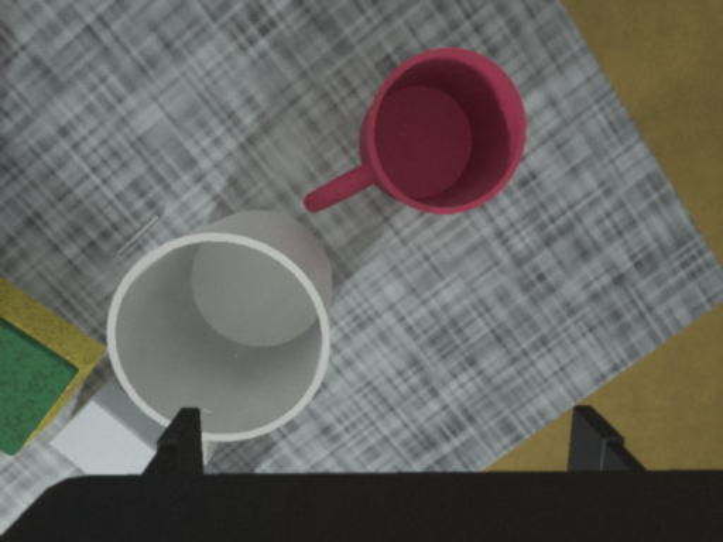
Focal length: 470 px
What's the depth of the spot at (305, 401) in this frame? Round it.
around 19 centimeters
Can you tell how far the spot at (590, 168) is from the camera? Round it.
around 28 centimeters
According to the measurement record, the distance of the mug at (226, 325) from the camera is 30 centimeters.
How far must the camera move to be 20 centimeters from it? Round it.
10 centimeters
